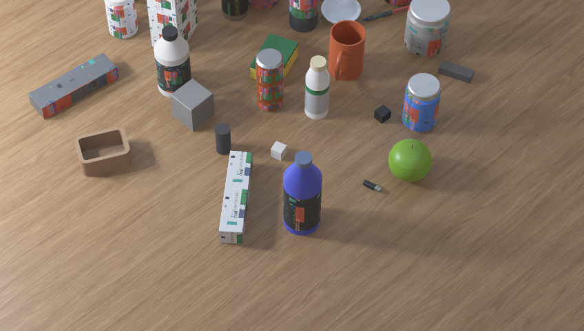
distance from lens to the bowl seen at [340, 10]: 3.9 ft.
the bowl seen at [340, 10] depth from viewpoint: 3.9 ft
